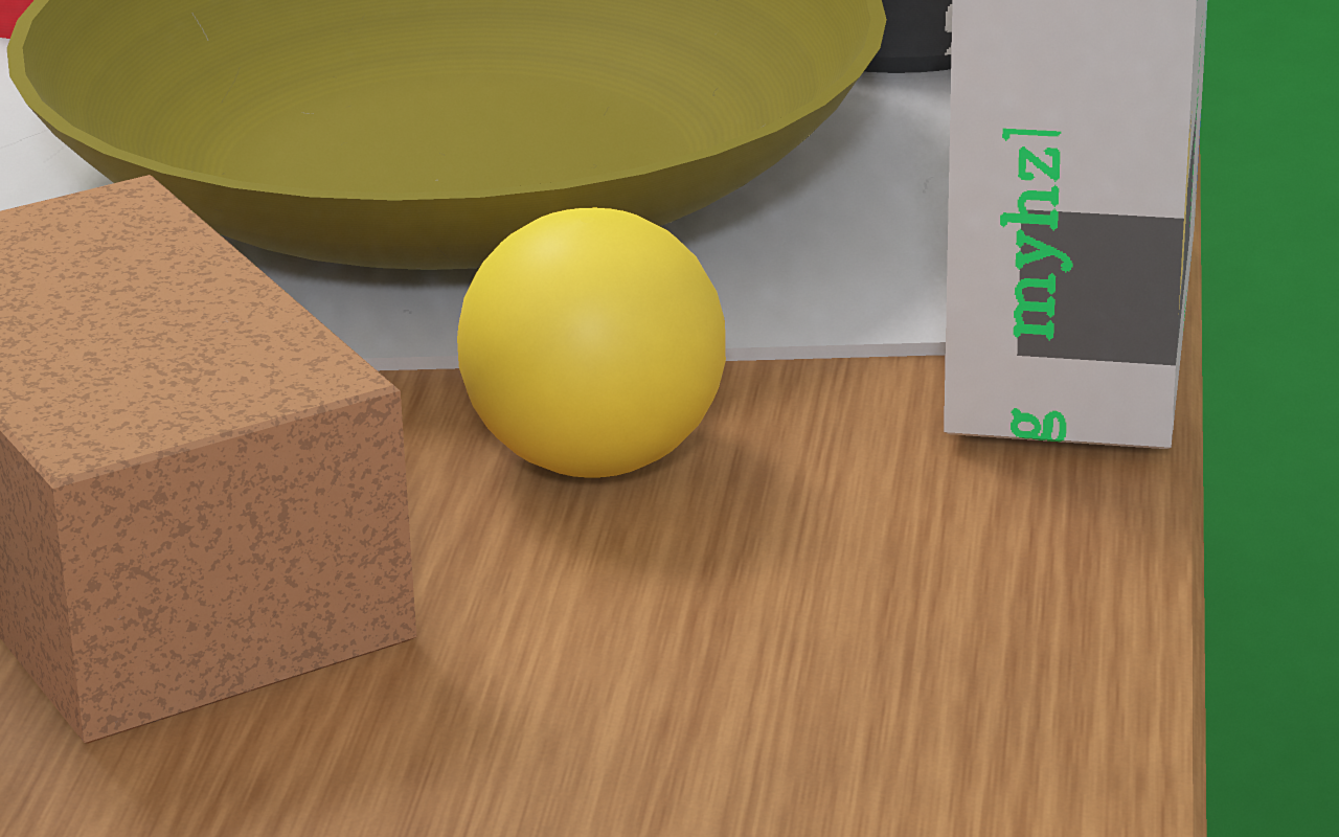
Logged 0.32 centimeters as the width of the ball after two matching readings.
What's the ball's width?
Roughly 4.3 centimeters. The 0.32 centimeters figure must have the wrong number or unit.

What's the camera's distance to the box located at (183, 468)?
The box located at (183, 468) sits about 47.7 centimeters away.

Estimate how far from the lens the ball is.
Depth: 52.8 centimeters.

